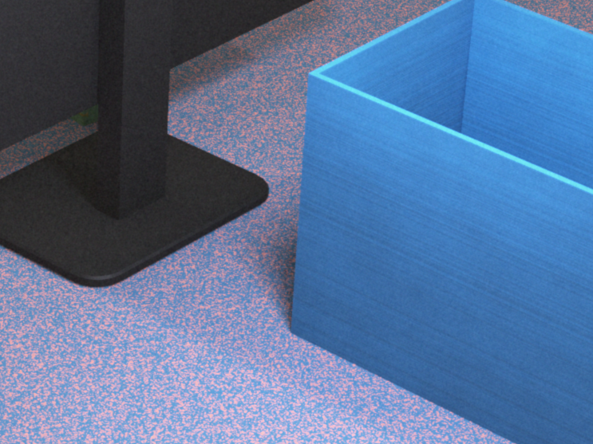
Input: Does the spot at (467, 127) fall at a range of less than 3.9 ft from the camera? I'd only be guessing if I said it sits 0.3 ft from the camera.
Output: No.
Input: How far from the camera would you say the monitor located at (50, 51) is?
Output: Roughly 6.7 ft from the viewpoint.
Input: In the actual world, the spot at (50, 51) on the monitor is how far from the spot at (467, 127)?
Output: Around 1.1 ft, point to point.
